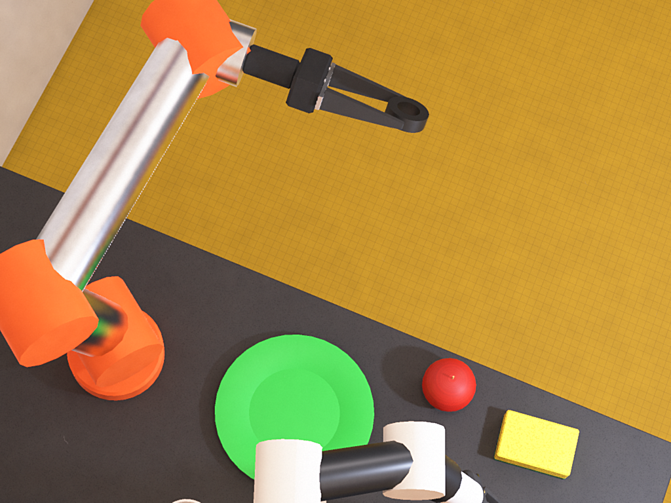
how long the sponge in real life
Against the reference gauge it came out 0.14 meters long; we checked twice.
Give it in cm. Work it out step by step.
Physical size ≈ 14.0 cm (as stated)
So the length is 14.0 cm.
